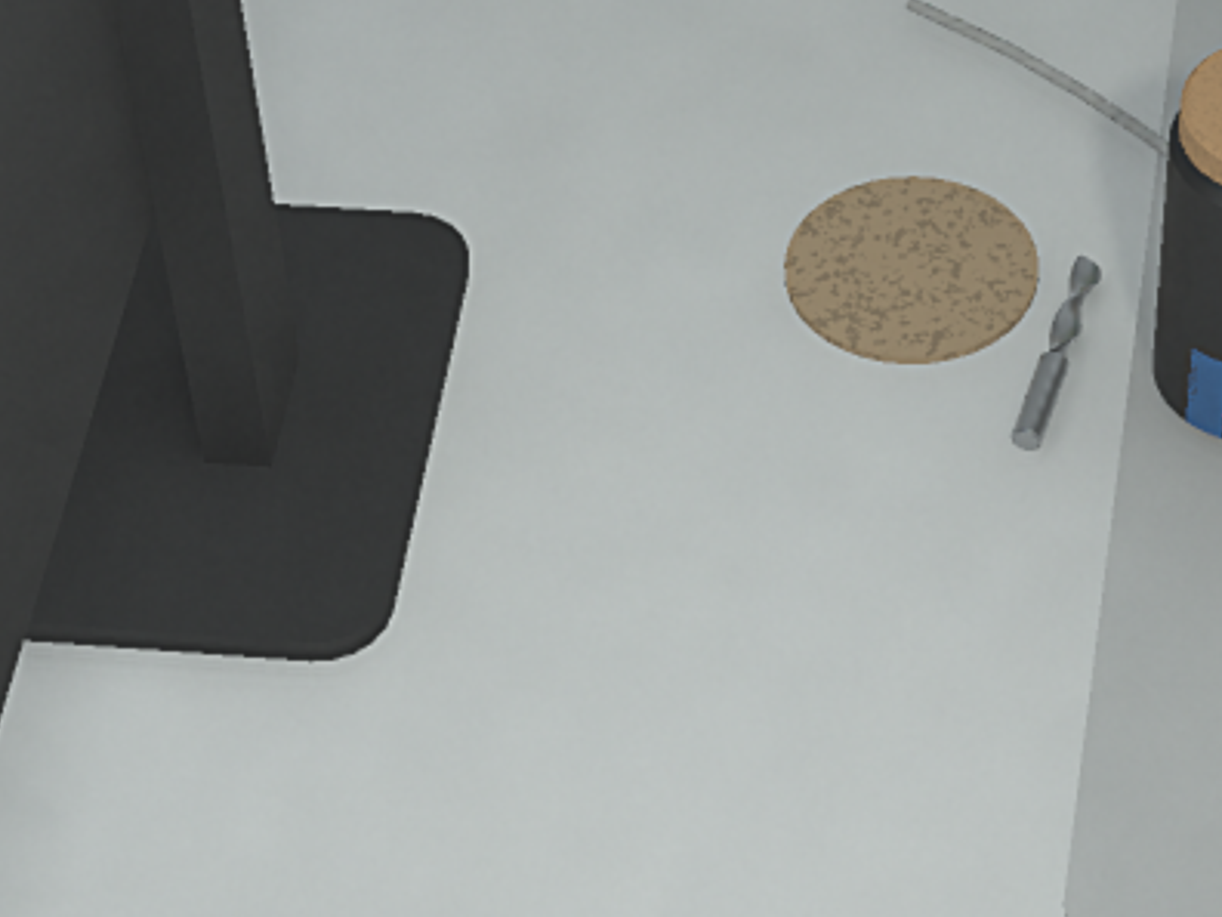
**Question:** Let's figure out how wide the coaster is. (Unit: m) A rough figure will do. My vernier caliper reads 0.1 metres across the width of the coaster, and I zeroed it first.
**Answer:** 0.1 metres.

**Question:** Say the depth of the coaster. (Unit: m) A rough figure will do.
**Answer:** ~1.6 metres.

